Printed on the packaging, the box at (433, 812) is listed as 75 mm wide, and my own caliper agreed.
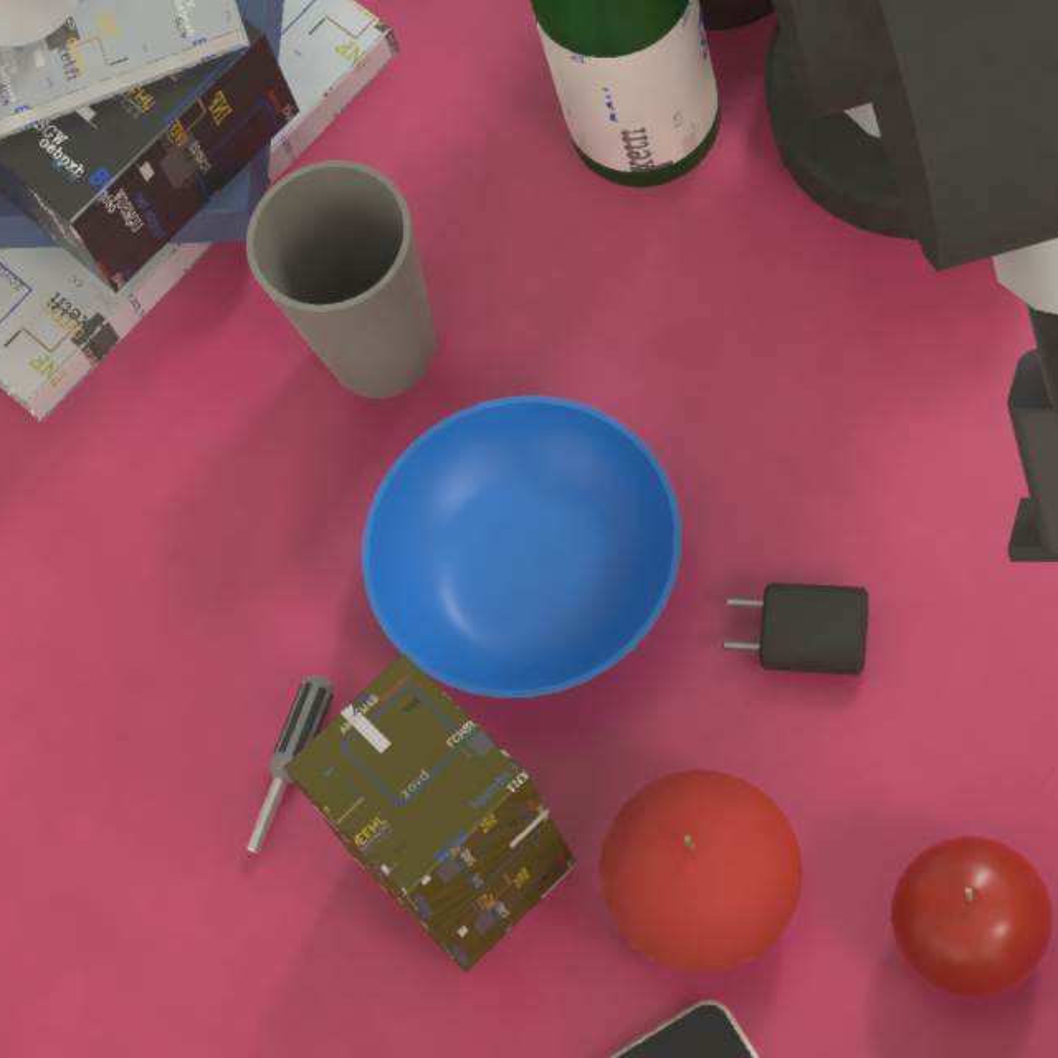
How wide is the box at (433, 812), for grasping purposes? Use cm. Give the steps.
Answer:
Physical size ≈ 7.5 cm (your figure)
Answer: 7.5 cm
